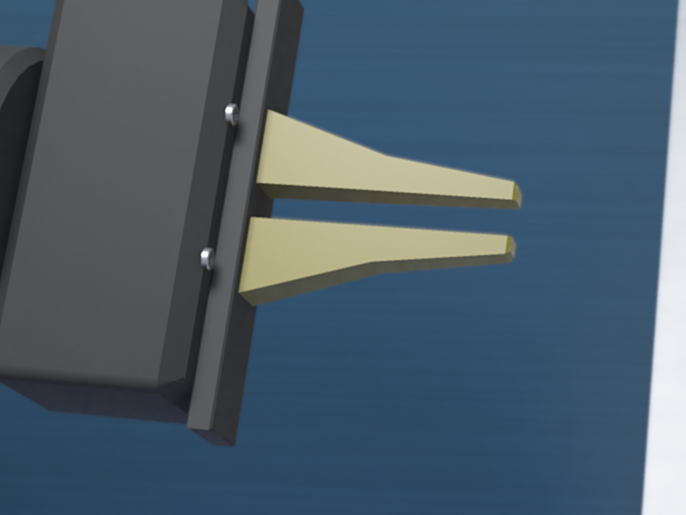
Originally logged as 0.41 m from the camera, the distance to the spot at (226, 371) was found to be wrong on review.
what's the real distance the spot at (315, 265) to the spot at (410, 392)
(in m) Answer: 0.373m
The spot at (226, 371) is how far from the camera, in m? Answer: 0.413m
